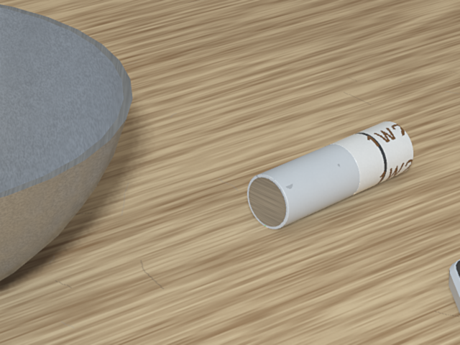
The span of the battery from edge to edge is 2.1 centimeters.
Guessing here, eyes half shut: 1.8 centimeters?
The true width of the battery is 2.1 centimeters.
